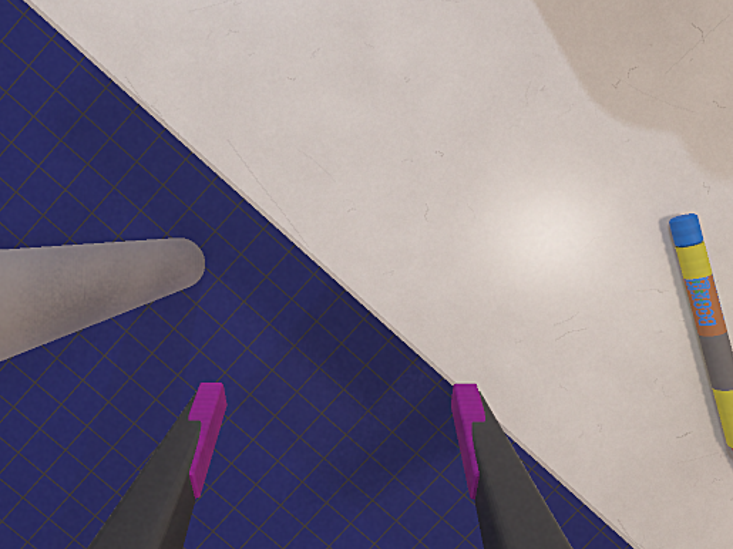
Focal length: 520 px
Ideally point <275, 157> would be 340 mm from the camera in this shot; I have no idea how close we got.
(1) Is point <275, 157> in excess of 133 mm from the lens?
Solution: Yes.
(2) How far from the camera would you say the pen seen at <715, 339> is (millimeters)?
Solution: 216 mm.
